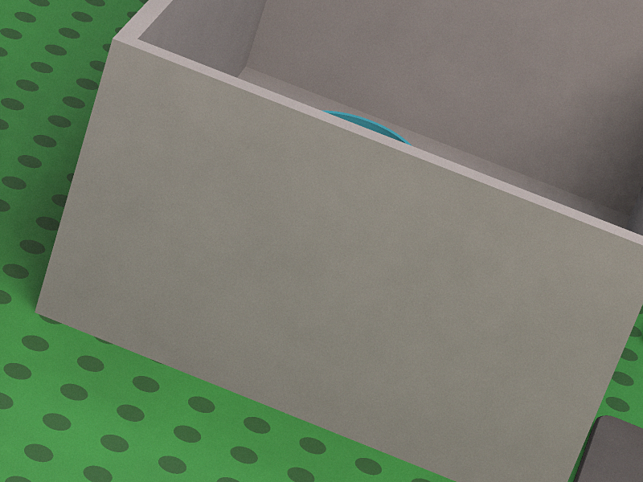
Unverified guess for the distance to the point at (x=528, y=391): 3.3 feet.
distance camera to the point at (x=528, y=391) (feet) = 4.2
